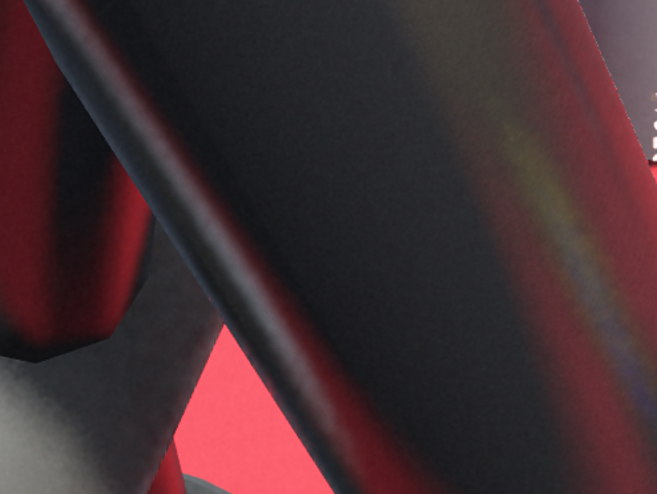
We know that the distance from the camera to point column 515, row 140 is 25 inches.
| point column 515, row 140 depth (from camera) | 25 inches |
